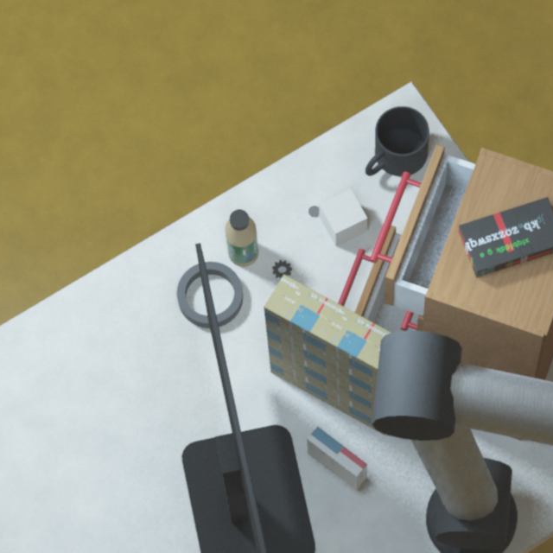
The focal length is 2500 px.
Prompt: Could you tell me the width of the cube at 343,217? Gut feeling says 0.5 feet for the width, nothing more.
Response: 0.2 feet

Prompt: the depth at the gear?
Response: 12.7 feet

